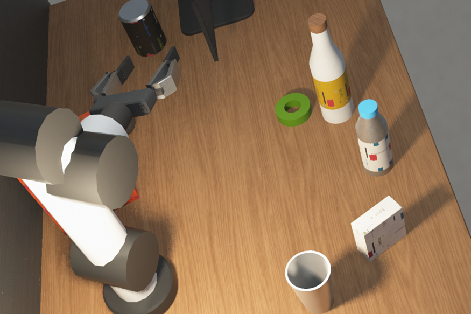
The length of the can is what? 12.6 centimetres
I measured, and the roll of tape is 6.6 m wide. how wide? I think there's been a mix-up: it looks like 6.6 centimetres, not 6.6 m.
